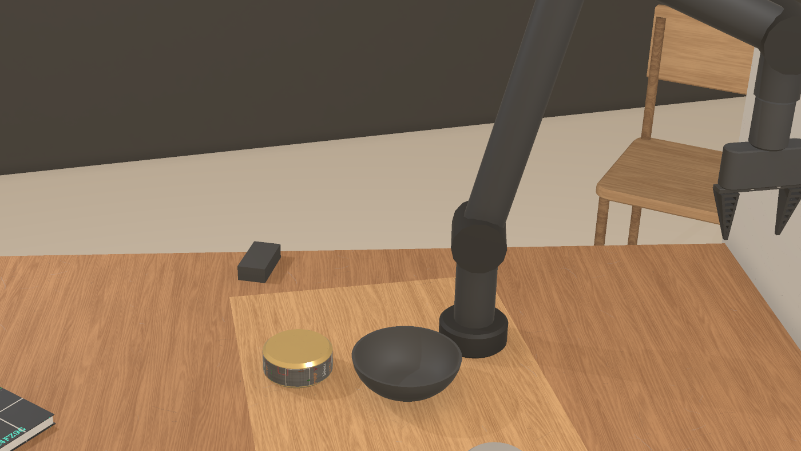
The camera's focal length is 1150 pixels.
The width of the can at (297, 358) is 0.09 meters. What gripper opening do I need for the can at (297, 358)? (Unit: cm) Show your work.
Real size ≈ 9.0 cm (given)
No estimate is needed, so the answer is 9.0 cm.
